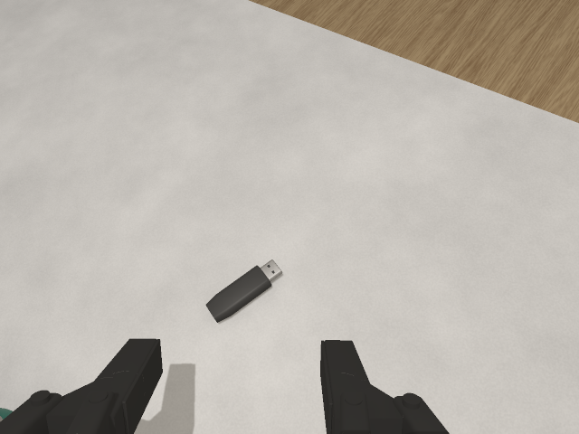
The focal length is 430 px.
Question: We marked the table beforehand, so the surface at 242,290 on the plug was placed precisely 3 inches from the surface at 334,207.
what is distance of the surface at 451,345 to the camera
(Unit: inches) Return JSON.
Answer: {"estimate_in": 8.5}

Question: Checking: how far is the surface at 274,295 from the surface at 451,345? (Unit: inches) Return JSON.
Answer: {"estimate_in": 3.8}

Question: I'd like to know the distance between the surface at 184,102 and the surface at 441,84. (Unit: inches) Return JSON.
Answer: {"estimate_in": 7.5}

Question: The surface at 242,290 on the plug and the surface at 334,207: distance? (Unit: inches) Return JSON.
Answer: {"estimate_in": 3}

